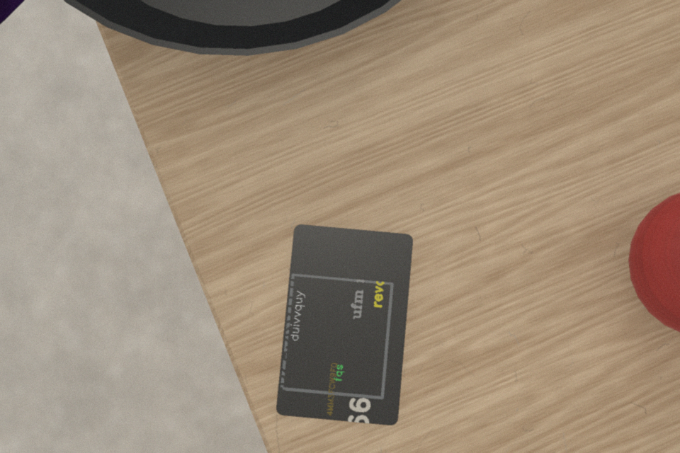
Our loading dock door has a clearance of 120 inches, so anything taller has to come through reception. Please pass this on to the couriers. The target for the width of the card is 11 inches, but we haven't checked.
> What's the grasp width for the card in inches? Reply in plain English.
Approximately 2.1 inches.
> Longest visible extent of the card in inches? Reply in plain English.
Looks like 3.4 inches.
